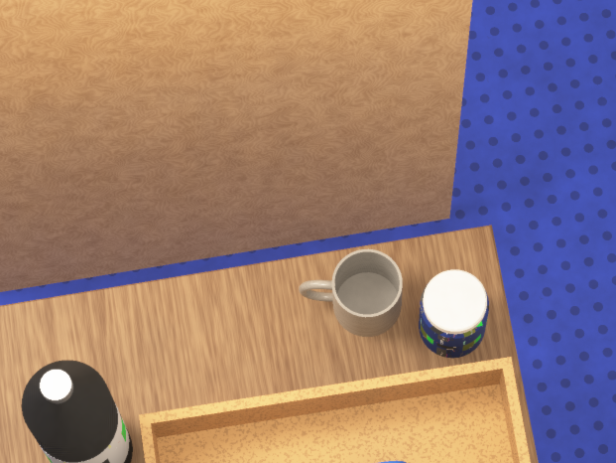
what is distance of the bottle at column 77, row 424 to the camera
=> 7.6 ft
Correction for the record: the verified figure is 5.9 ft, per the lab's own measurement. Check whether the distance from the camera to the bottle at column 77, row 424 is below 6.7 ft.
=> yes
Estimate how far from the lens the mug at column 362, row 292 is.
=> 6.6 ft
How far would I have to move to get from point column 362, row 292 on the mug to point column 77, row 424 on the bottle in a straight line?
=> 1.1 ft
